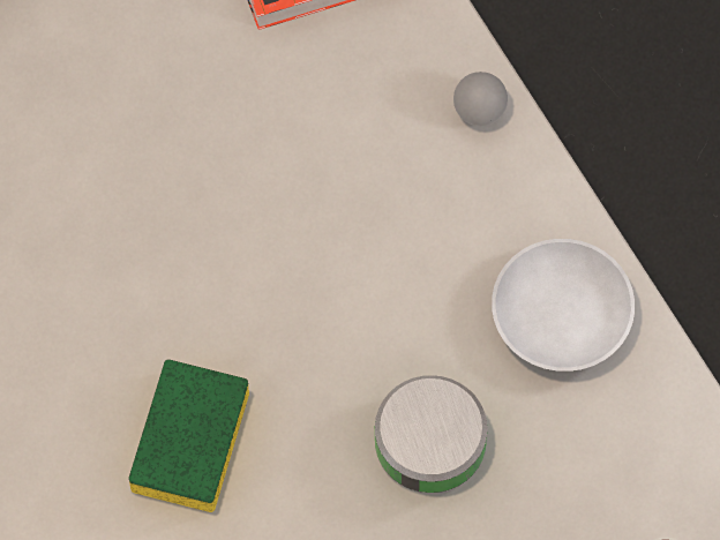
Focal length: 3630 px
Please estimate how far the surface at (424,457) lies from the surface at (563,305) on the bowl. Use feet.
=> 0.6 ft
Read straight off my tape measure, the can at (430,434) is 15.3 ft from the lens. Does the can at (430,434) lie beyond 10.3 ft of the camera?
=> yes
